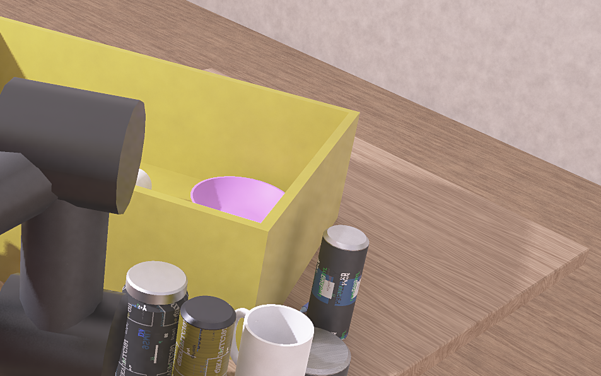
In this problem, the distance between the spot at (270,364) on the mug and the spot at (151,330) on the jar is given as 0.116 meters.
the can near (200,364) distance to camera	0.821 meters
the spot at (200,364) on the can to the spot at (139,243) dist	0.184 meters
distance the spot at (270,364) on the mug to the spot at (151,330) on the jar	0.116 meters
